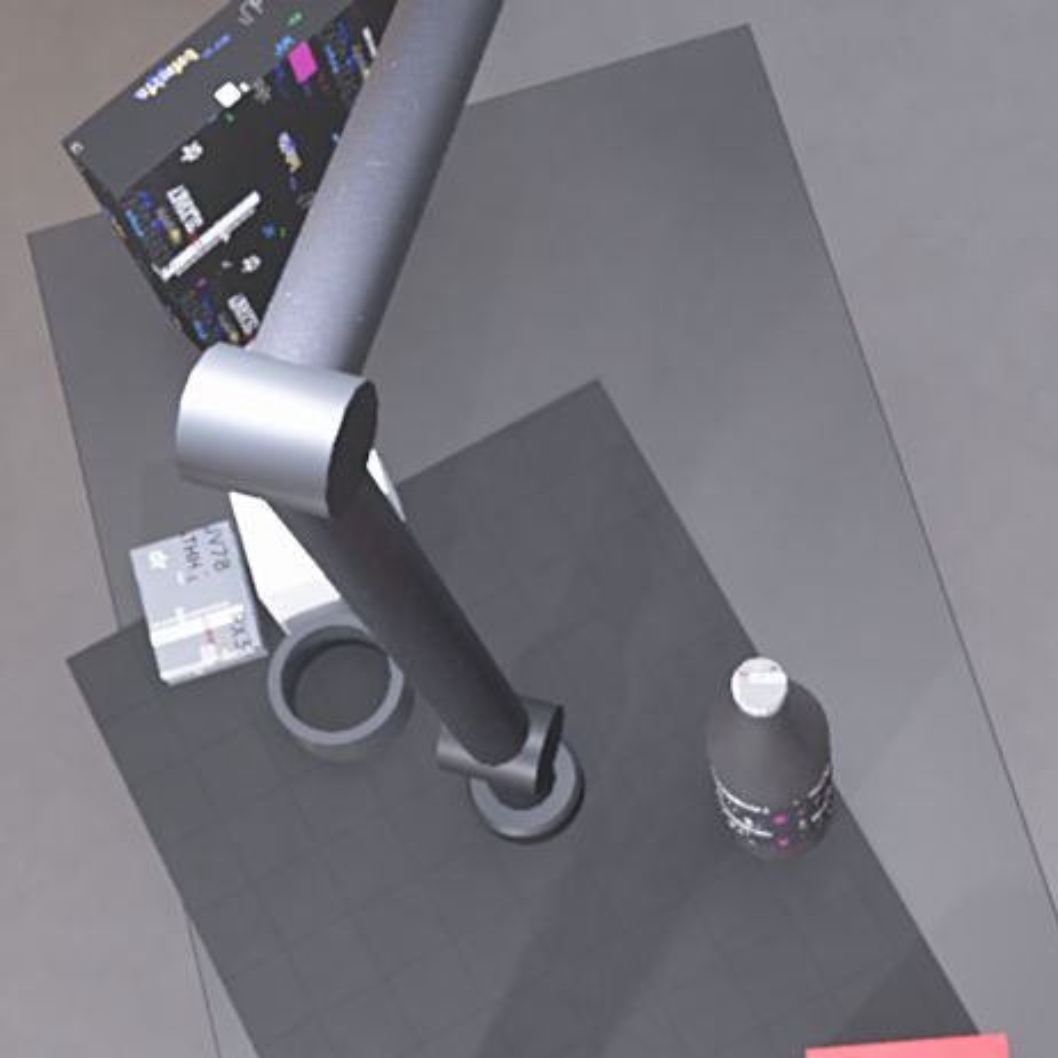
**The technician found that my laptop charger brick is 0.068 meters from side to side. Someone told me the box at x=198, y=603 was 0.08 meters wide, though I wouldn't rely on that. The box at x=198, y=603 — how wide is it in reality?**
0.07 meters

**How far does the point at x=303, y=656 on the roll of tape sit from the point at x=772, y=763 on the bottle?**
0.41 meters

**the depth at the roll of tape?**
1.82 meters

